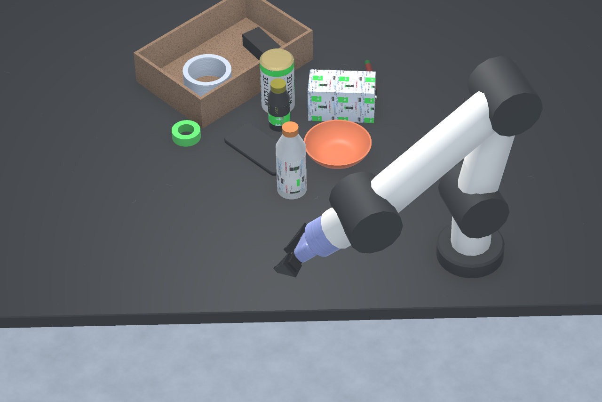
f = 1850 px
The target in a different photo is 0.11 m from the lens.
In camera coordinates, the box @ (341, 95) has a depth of 3.57 m.
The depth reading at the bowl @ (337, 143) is 3.57 m.
